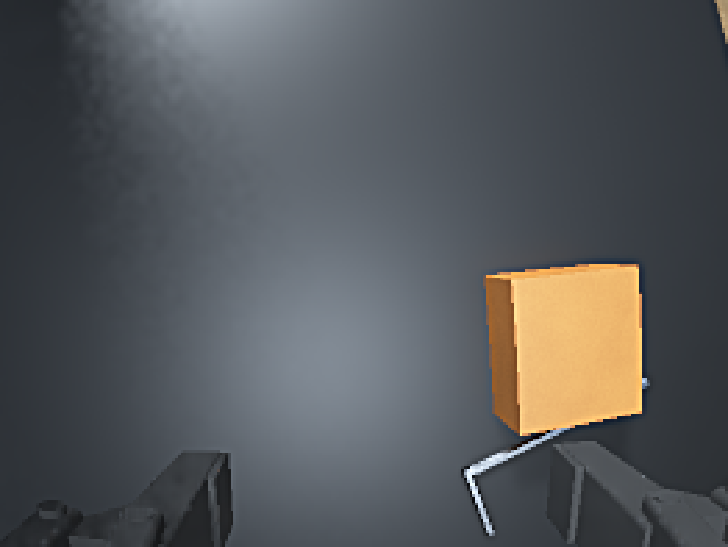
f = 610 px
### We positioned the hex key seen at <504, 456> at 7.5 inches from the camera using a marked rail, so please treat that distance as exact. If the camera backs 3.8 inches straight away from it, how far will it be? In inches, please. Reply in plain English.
It works out to 11.3 inches.

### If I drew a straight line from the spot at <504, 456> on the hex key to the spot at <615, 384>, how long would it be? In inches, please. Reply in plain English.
It comes to 1.8 inches.

